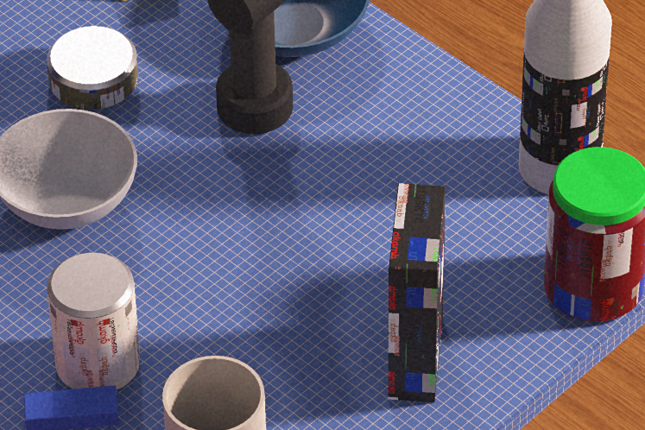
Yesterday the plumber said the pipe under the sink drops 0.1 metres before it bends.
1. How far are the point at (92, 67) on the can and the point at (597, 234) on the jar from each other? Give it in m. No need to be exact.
about 0.5 metres
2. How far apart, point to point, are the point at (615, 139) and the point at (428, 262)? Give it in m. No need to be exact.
about 1.5 metres
